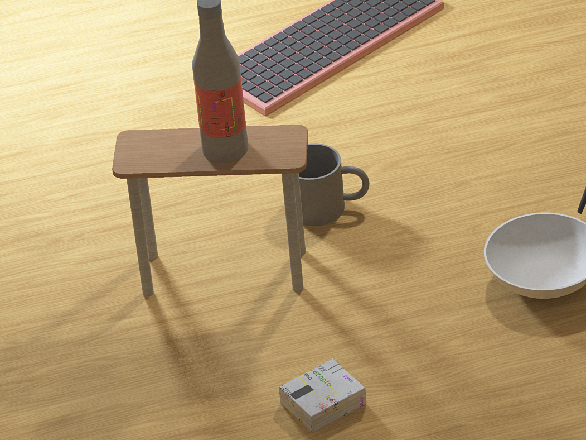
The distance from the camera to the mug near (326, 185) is 12.3 feet.
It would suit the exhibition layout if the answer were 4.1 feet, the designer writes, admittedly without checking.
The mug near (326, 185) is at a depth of 12.3 feet.
